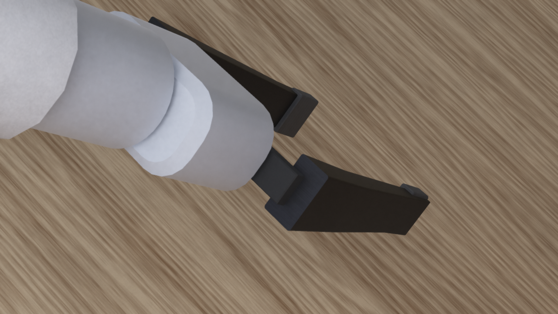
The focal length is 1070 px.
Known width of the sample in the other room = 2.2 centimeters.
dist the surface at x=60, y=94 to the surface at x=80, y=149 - 29.7 centimeters
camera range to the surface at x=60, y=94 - 32.5 centimeters
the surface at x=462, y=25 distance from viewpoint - 75.8 centimeters
